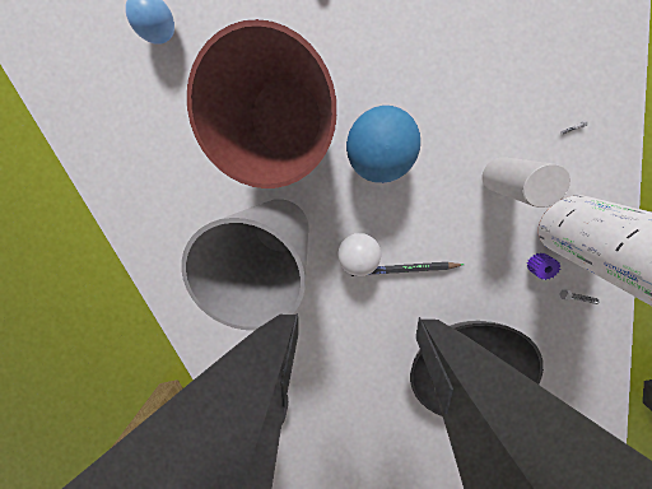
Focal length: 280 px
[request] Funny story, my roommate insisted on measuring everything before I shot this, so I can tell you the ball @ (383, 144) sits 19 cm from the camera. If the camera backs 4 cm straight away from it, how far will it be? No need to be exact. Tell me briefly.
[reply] It works out to 23 cm.
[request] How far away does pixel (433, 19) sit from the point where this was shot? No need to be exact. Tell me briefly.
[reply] The camera sees pixel (433, 19) at a depth of 21 cm.
